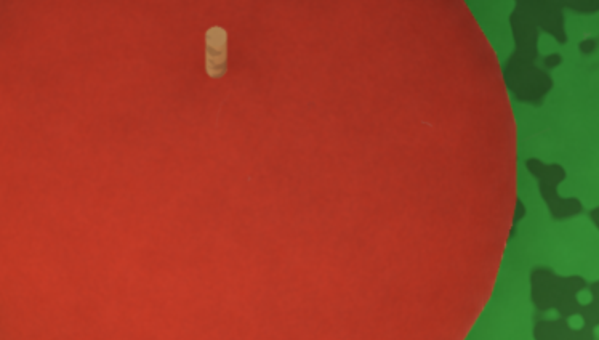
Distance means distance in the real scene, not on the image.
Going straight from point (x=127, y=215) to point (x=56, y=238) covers 1 cm.
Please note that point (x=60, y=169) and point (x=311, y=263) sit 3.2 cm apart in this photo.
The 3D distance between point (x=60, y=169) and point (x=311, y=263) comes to 3.2 cm.
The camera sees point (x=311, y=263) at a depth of 53.9 cm.
